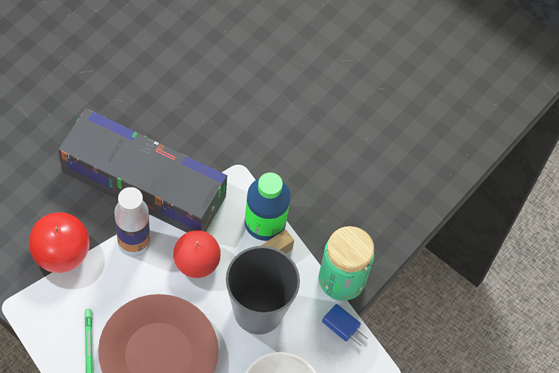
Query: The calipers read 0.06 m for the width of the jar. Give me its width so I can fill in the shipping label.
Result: 0.06 m
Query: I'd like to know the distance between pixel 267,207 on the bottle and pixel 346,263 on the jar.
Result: 0.13 m
